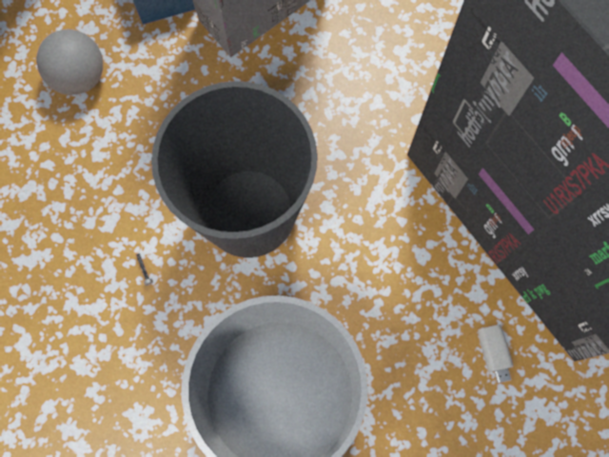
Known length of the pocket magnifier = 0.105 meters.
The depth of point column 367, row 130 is 0.48 meters.
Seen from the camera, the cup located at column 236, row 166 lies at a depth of 0.46 meters.
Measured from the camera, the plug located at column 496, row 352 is 0.438 meters away.
